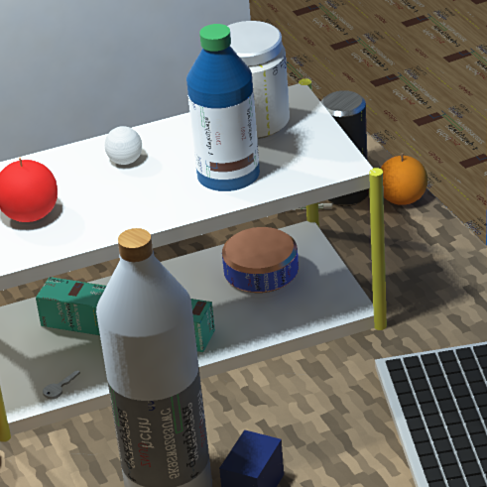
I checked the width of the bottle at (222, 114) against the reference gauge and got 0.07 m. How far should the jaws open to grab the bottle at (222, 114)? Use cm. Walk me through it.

True span ≈ 7.0 cm, as given
So the width is 7.0 cm.
